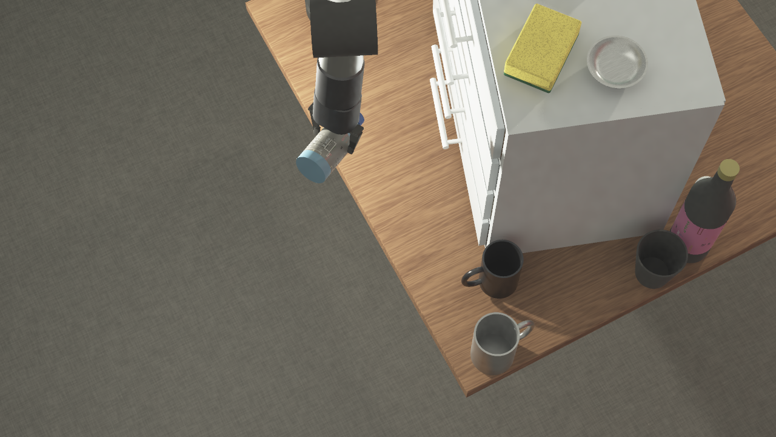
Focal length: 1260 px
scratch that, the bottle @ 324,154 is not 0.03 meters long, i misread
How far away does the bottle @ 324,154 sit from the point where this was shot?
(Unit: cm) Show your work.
True size: about 8.1 cm
Edges: (305, 176), (340, 134)
Size in the image = sqrt((340 - 305)^2 + (176 - 134)^2) = 55 px
Distance from the camera = focal length * true size / size in the image = 1260 * 8.1 / 55 = 185.6 cm
